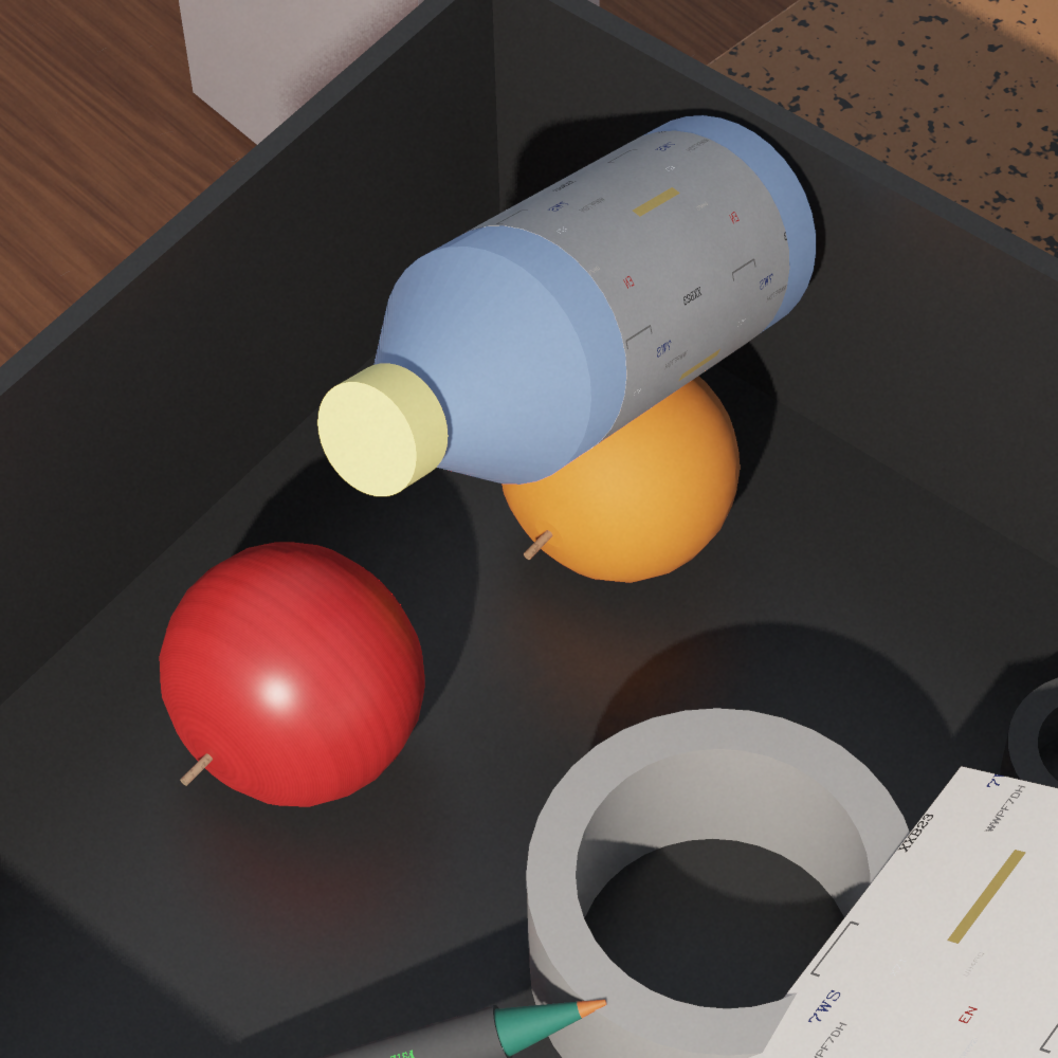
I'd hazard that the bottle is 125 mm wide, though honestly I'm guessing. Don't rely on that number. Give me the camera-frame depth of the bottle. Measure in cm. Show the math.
True size ≈ 6.3 cm
Edges: (503, 212), (622, 425)
Size in the image = sqrt((622 - 503)^2 + (425 - 212)^2) = 244 px
Focal length ≈ 2880 px
Distance = focal length * true size / size in the image = 2880 * 6.3 / 244 = 74.4 cm
